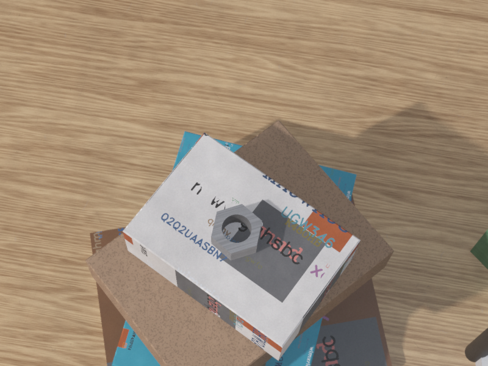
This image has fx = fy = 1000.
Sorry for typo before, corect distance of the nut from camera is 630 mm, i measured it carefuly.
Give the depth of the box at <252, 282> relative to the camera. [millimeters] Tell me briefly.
626 mm from the camera.
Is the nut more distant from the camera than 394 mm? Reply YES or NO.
YES.
